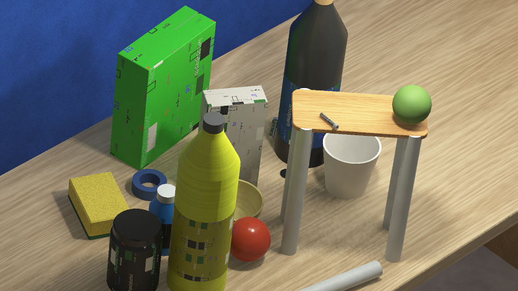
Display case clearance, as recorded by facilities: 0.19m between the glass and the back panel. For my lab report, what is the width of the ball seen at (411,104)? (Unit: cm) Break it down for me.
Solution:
Distance from the camera ≈ 387.5 cm
Opposite edges: (398, 118), (425, 91)
Apparent size = sqrt((425 - 398)^2 + (118 - 91)^2) = 38 px
Focal length ≈ 2710 px
Physical size = distance from the camera * apparent size / focal length = 387.5 * 38 / 2710 = 5.4 cm
